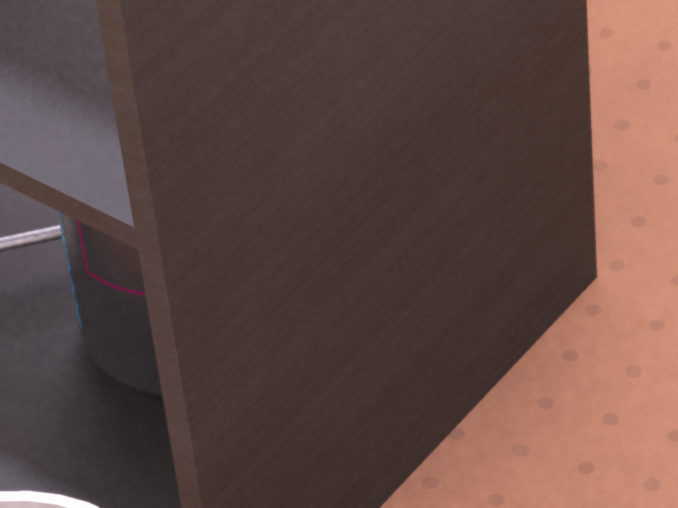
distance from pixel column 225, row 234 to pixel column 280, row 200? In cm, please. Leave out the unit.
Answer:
2.2
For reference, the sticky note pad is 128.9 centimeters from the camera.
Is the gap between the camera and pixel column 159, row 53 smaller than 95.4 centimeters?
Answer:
Yes
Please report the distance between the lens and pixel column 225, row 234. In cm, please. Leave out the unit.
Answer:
84.7
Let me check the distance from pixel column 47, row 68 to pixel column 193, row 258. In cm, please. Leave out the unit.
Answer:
7
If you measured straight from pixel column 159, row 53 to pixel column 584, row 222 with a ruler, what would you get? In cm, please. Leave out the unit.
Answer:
25.1
